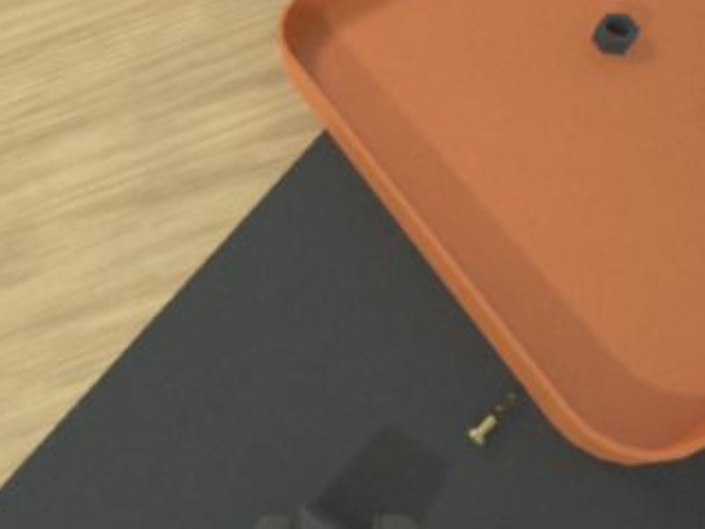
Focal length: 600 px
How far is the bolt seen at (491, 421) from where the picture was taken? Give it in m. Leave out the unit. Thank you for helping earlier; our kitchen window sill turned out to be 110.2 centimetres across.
0.25
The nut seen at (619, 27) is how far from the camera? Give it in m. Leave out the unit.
0.316
